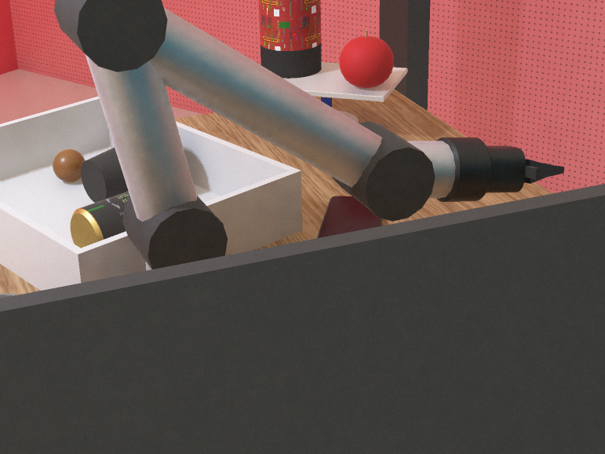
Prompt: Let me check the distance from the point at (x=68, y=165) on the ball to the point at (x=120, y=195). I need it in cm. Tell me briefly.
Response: Somewhere around 20.9cm.

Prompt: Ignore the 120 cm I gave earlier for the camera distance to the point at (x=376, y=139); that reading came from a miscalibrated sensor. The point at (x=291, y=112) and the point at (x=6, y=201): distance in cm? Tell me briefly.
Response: Roughly 50.9cm in a straight line.

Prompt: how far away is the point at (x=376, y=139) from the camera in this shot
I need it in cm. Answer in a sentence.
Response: The camera is 112.2cm from the point at (x=376, y=139).

